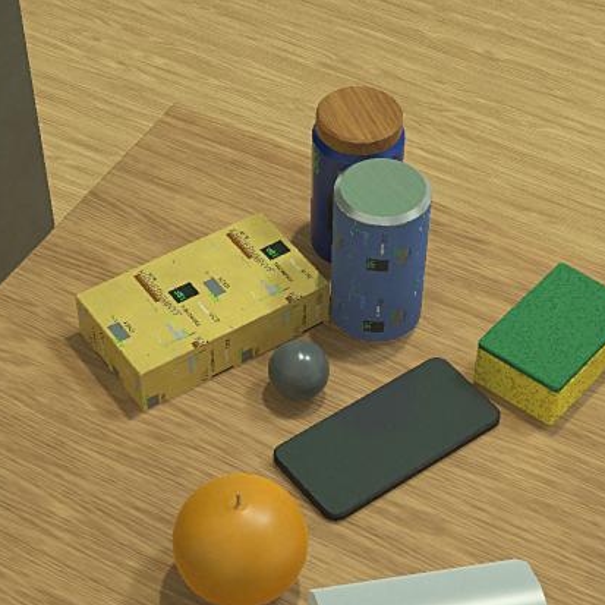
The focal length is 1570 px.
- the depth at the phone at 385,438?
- 105.6 centimetres
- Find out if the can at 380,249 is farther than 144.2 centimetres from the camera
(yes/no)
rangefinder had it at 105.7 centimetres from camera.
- no
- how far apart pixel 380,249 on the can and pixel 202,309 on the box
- 13.3 centimetres
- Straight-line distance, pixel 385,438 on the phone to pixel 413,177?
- 17.7 centimetres
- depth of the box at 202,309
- 109.5 centimetres
